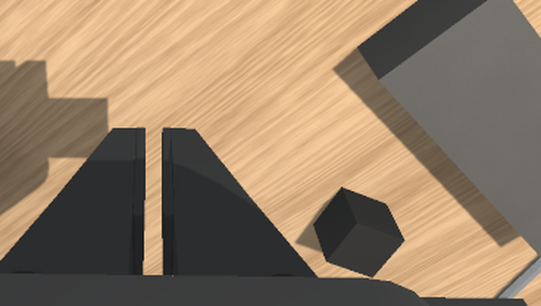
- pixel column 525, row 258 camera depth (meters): 0.349
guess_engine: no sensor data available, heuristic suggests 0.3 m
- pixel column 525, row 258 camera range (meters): 0.349
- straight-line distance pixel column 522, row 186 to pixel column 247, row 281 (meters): 0.226
